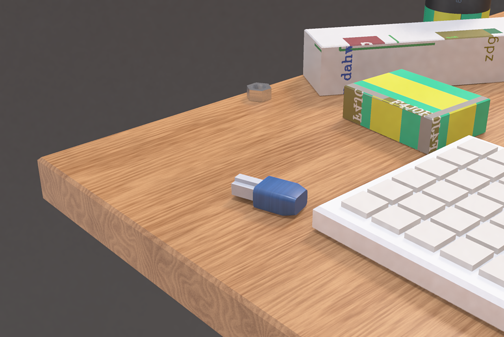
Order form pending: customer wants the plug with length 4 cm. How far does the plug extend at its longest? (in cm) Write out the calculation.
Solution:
Distance from the camera ≈ 37.1 cm
Edges: (231, 183), (306, 203)
Span in the image = √((306 − 231)² + (203 − 183)²) = 78 px
Focal length ≈ 710 px
Physical span = distance from the camera × span in the image / focal length = 37.1 × 78 / 710 = 4.1 cm
